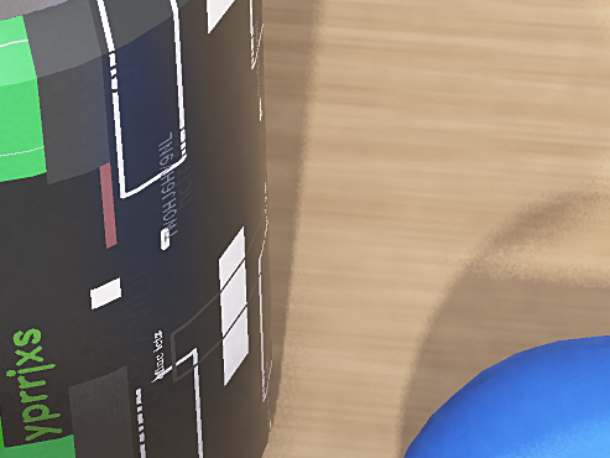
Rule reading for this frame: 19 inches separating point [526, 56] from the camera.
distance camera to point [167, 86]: 13.8 inches
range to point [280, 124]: 18.6 inches
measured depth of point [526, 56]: 19 inches
